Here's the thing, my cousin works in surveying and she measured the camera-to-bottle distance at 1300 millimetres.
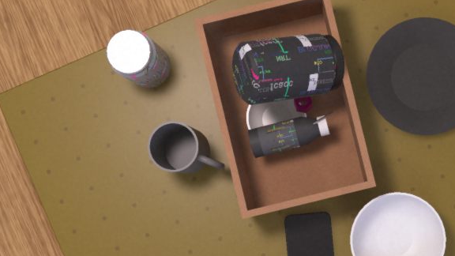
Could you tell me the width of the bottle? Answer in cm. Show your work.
Distance = 130.0 cm (as stated)
Edge pixels: (285, 120), (292, 147)
Span in the image = √((292 - 285)² + (147 - 120)²) = 28 px
Focal length ≈ 790 px
Physical span = distance · span in the image / focal length = 130.0 · 28 / 790 = 4.6 cm
